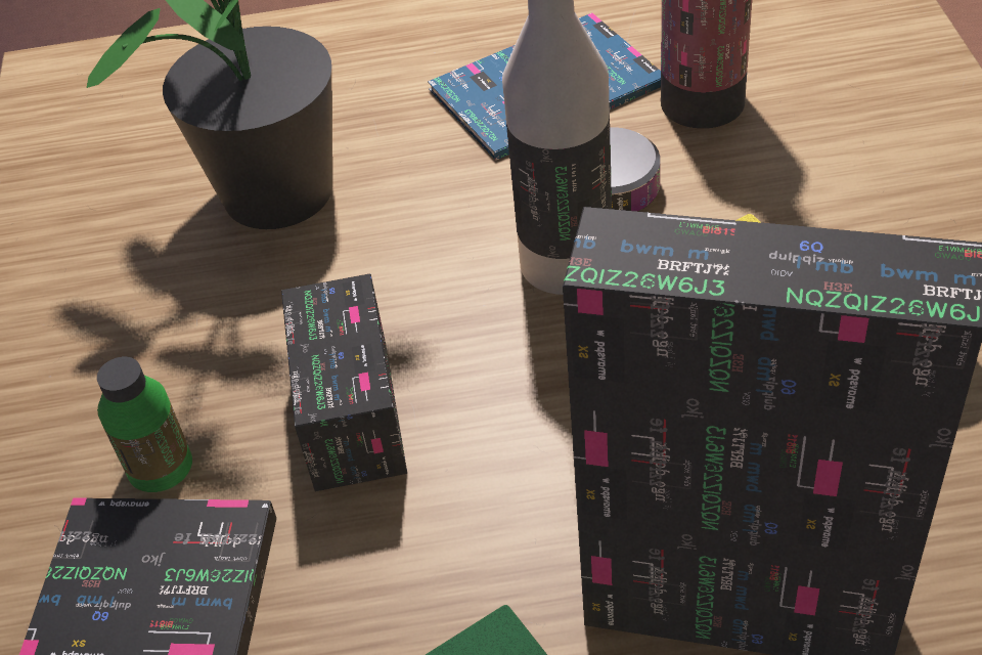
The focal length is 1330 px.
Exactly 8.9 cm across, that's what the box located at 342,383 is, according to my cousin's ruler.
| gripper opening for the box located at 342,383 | 8.9 cm |
